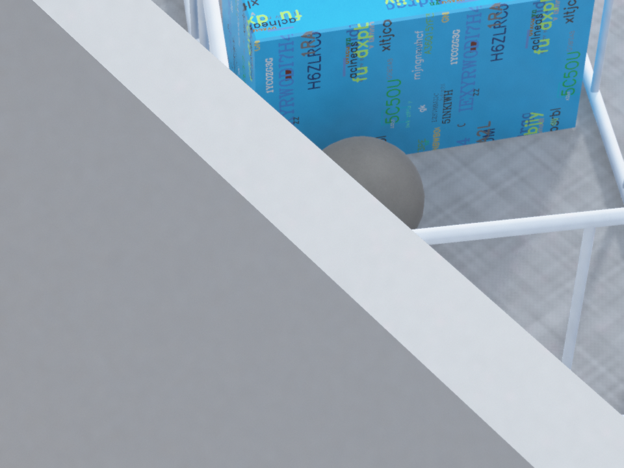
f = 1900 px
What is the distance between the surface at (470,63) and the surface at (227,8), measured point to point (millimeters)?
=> 93 mm
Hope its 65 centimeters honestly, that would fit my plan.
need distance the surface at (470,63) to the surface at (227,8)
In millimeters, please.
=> 93 mm
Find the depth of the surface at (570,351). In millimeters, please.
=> 573 mm
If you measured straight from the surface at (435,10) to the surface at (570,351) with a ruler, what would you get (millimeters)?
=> 135 mm
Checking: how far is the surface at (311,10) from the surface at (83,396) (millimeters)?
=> 176 mm
